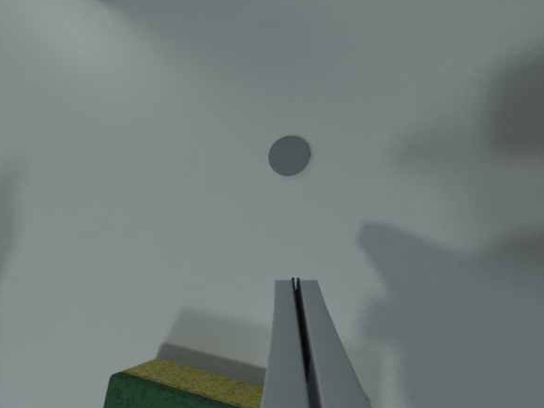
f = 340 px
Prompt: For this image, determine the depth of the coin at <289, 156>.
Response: 20.4 centimeters

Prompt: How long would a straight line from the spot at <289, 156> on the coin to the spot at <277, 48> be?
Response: 7.8 centimeters

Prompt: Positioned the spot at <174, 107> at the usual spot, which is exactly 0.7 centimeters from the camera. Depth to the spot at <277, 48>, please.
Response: 22.5 centimeters

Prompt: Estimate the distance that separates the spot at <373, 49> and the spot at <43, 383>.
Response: 30.1 centimeters

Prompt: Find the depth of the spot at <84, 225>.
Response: 23.9 centimeters

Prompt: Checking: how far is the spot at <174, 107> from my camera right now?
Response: About 23.9 centimeters, going by the photo. Is 0.7 centimeters a typo?

